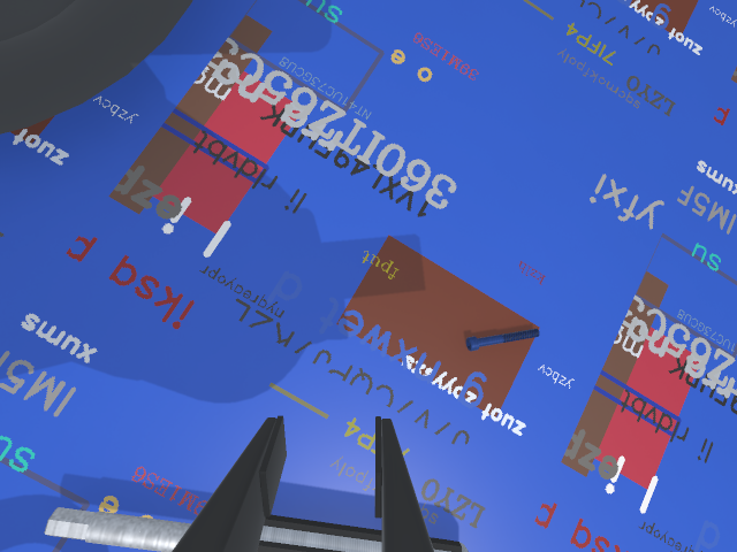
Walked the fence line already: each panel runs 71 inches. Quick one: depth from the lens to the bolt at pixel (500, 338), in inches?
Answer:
~5.4 inches
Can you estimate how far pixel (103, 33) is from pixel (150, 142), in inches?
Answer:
~1.2 inches
